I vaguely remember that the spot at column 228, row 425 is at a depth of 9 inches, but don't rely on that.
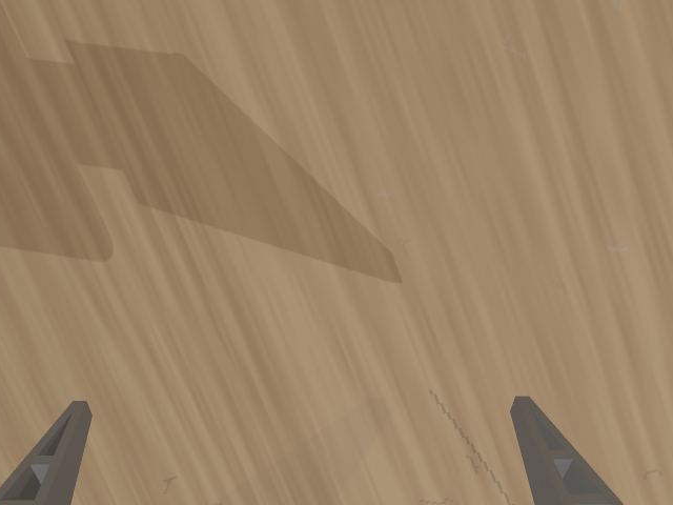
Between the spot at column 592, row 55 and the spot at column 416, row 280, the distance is 3 inches.
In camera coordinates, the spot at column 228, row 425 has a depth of 7 inches.
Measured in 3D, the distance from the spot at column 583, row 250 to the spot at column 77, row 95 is 5 inches.
